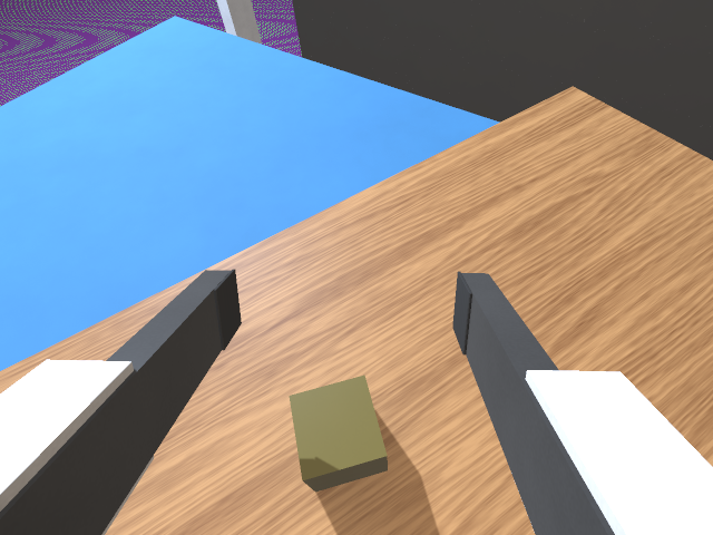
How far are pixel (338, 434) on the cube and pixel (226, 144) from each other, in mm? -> about 278 mm
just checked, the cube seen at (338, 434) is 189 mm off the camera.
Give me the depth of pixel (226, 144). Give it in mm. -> about 390 mm
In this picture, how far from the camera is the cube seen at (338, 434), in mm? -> 189 mm
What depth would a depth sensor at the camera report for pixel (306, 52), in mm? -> about 807 mm
